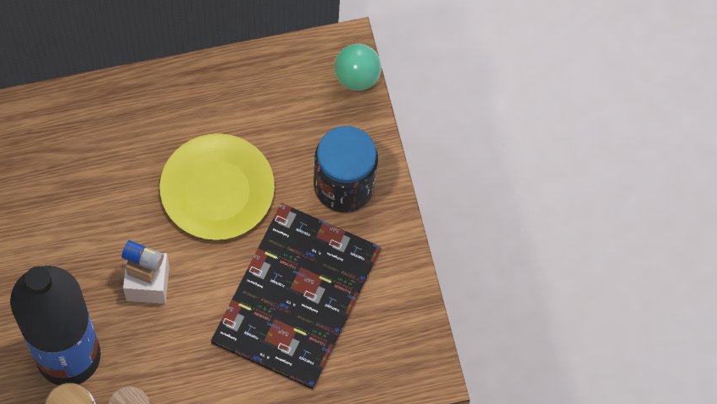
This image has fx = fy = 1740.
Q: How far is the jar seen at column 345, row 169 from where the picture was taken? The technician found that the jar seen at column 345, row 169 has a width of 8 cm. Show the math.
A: Real size: about 8.0 cm (as stated)
Edge pixels: (315, 167), (376, 170)
Size in the image = sqrt((376 - 315)^2 + (170 - 167)^2) = 61 px
Distance = focal length * real size / size in the image = 1740 * 8.0 / 61 = 228.2 cm
